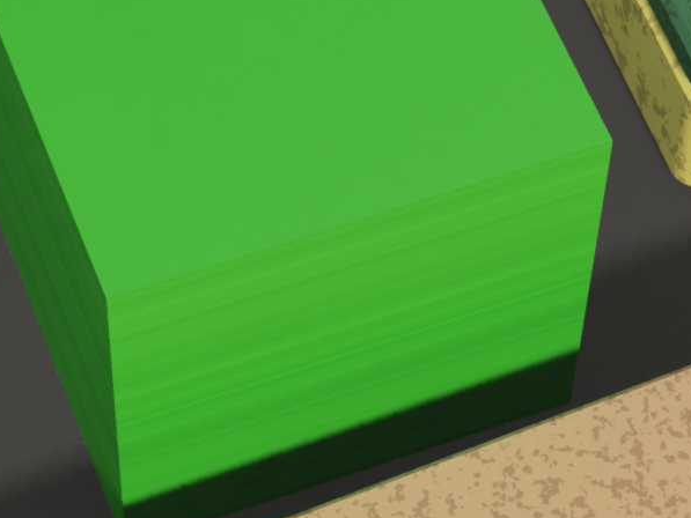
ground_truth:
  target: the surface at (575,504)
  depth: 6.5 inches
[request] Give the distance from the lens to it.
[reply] 6.5 inches
